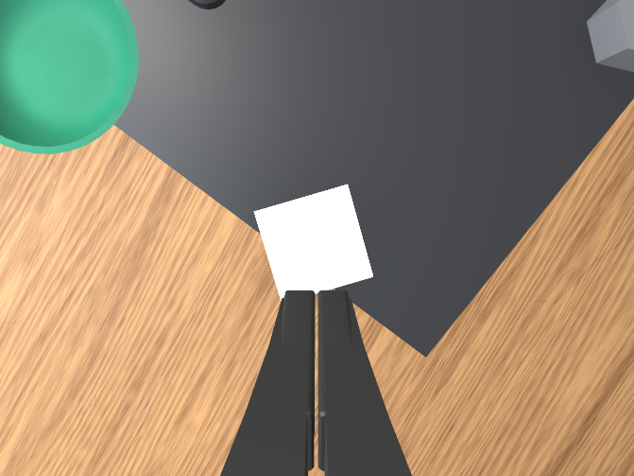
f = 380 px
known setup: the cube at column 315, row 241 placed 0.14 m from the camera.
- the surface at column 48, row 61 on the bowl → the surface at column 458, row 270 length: 0.203 m.
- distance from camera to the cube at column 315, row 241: 0.14 m.
